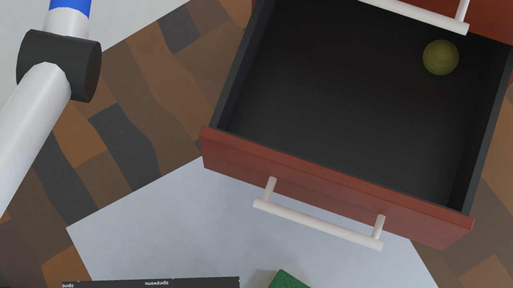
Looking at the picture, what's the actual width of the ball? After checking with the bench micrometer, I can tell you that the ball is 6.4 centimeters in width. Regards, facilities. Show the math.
Actual span ≈ 6.4 cm (as stated)
There's nothing to calculate: the width is 6.4 cm.
